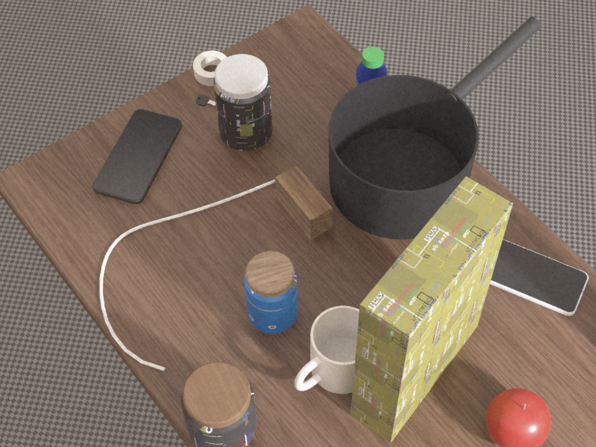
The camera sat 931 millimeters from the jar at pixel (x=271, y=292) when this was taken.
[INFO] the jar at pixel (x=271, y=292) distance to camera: 931 millimeters
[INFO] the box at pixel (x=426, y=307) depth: 769 millimeters
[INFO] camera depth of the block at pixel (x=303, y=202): 1040 millimeters
